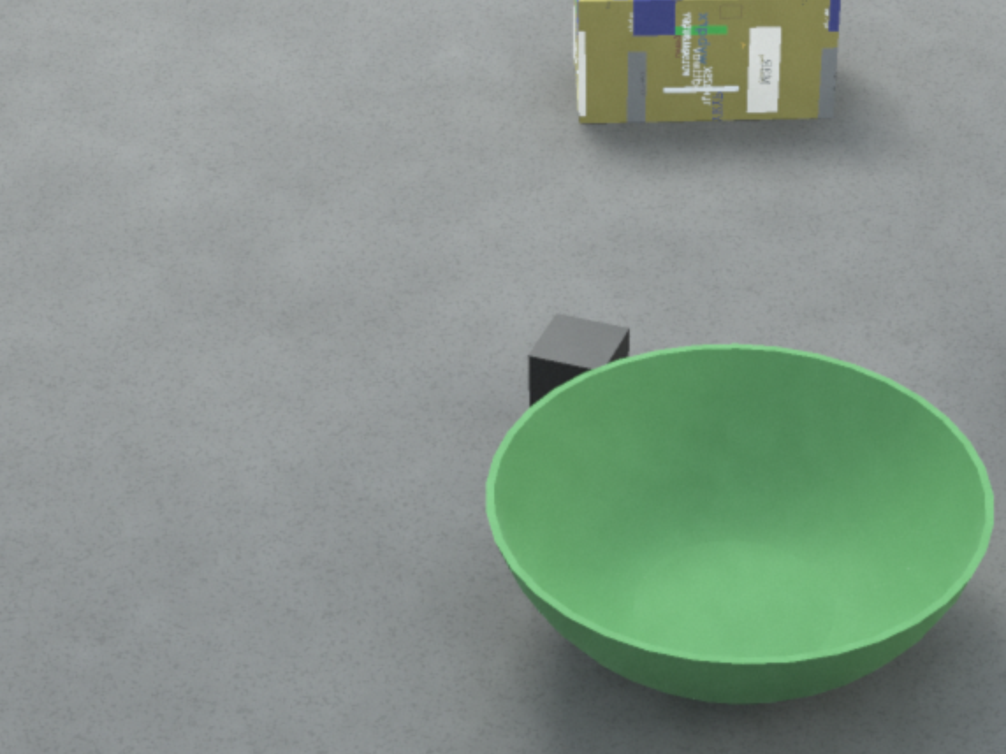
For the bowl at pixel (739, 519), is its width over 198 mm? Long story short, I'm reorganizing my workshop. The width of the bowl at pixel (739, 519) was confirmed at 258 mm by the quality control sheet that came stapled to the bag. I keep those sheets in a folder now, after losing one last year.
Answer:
Yes.
